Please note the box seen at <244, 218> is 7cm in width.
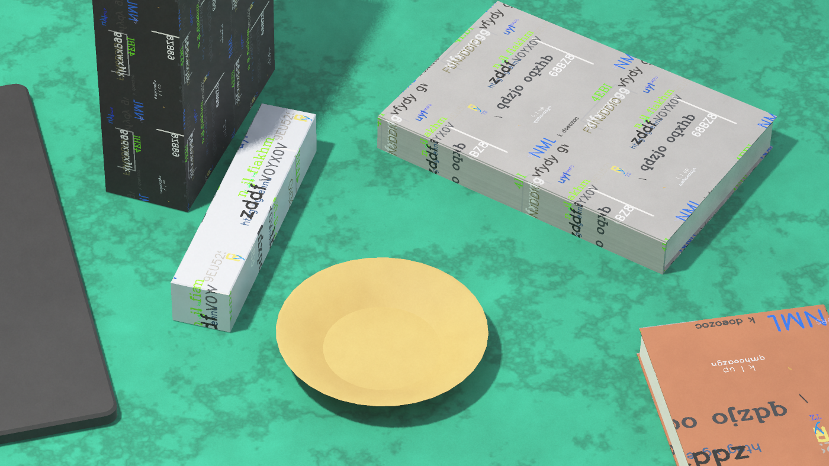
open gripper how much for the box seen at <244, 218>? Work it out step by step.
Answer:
Actual size ≈ 7.0 cm (from the question)
So the width is 7.0 cm.
